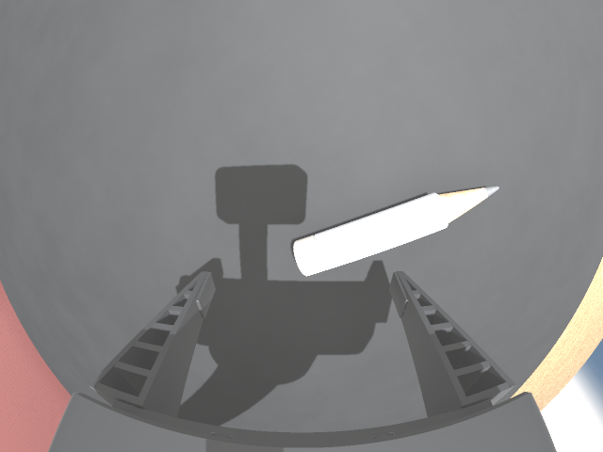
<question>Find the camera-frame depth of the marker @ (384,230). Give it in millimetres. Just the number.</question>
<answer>107</answer>
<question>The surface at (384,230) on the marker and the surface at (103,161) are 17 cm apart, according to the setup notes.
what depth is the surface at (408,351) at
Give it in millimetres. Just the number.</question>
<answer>162</answer>
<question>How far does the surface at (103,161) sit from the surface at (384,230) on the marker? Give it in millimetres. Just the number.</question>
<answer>170</answer>
